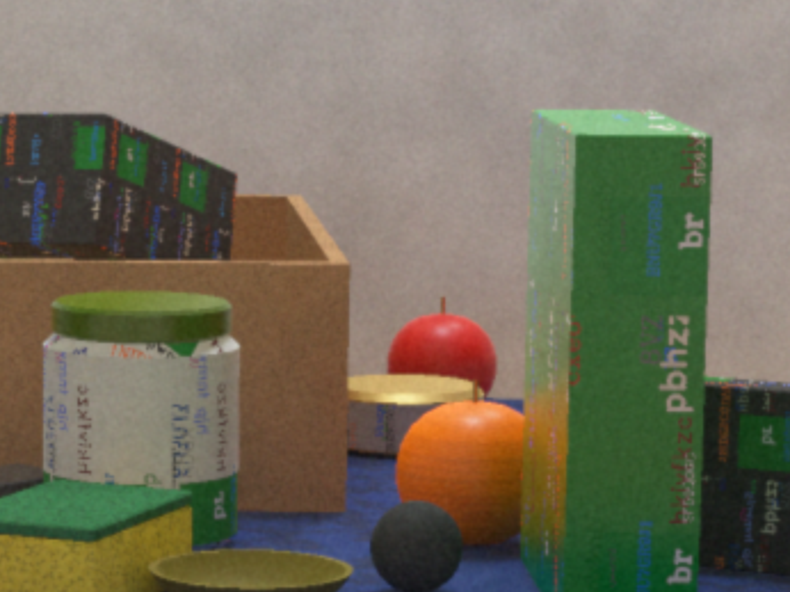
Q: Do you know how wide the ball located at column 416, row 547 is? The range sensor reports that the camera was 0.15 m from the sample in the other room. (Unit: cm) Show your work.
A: Depth ≈ 150.8 cm
Opposite edges: (383, 514), (449, 580)
Span in pixels = √((449 - 383)² + (580 - 514)²) = 93 px
Focal length ≈ 3550 px
Actual span = depth · span in pixels / focal length = 150.8 · 93 / 3550 = 4.0 cm
